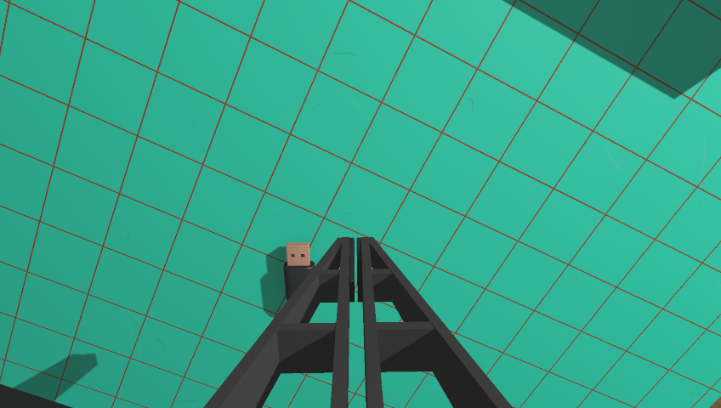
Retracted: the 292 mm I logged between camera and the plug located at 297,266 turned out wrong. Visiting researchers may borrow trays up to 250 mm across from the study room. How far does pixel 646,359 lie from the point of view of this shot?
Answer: 270 mm
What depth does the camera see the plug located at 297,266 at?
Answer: 235 mm
